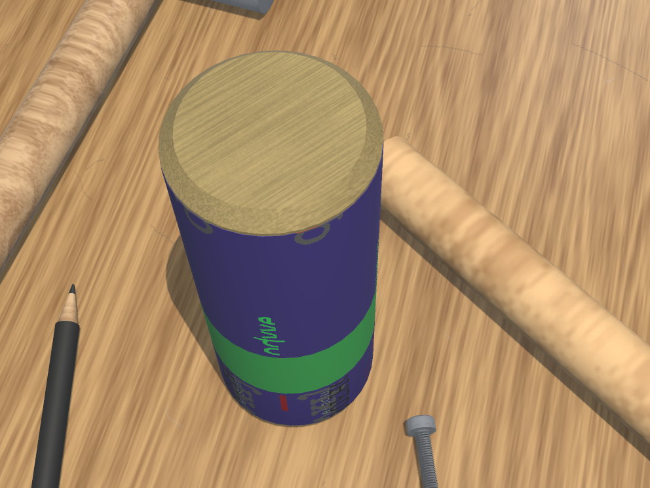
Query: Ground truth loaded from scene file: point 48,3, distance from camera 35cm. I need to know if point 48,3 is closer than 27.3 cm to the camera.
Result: No.
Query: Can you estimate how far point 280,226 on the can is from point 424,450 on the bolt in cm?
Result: 10.6 cm.
